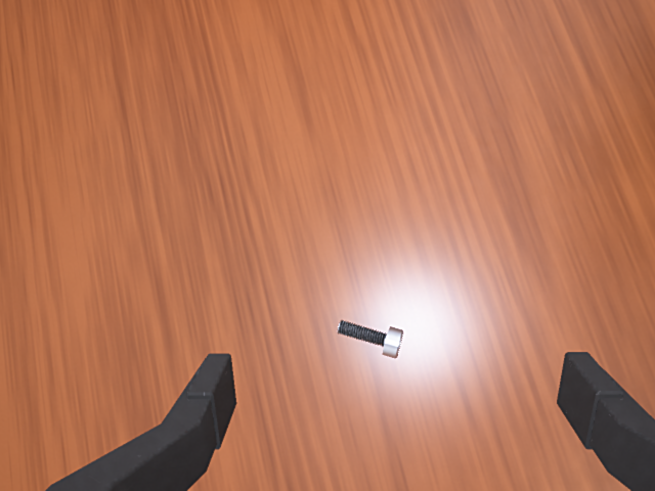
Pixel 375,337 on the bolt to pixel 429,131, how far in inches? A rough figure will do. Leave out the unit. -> 4
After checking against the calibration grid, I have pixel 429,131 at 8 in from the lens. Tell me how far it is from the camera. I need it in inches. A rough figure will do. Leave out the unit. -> 8
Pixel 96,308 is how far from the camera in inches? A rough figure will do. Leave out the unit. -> 9
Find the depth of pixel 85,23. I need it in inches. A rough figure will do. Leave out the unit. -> 10
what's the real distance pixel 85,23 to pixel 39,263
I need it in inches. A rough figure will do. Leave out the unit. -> 5
